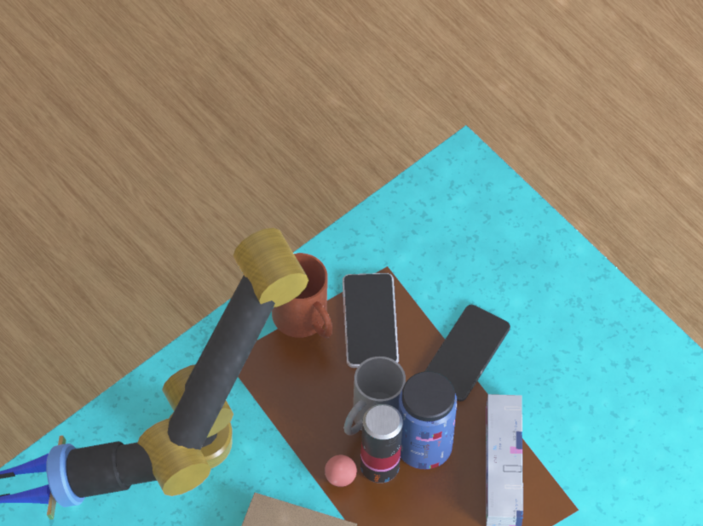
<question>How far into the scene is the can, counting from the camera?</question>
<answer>4.8 metres</answer>
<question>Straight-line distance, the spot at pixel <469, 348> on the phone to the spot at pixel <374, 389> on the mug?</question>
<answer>0.15 metres</answer>
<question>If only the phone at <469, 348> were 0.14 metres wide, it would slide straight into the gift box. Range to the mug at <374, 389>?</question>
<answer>4.96 metres</answer>
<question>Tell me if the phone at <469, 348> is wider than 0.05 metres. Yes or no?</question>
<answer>yes</answer>
